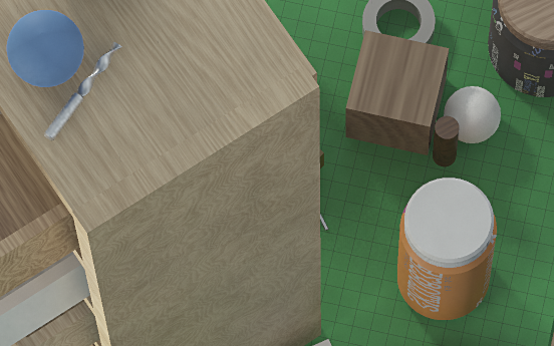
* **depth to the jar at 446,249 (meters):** 2.26
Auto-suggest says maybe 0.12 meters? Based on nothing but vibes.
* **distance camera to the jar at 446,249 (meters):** 2.26
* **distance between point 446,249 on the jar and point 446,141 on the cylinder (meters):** 0.13
